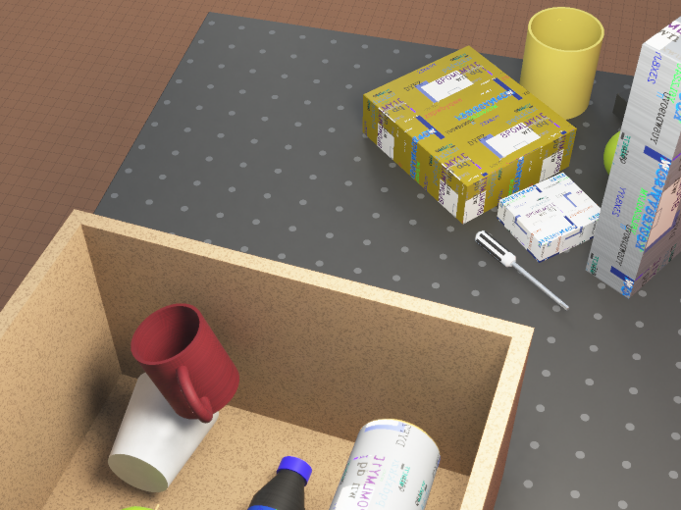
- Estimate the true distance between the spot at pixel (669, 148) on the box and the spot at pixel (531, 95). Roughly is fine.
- ~0.31 m
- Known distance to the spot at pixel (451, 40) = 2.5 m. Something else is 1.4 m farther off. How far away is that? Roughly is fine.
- Going by the figure you gave, it's 3.9 m.
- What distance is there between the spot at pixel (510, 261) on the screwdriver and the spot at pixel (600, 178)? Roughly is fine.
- Straight line: 0.19 m.
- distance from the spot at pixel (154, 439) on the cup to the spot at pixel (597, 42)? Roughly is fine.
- It comes to 0.72 m.
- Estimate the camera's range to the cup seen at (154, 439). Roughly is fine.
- The depth is 0.95 m.
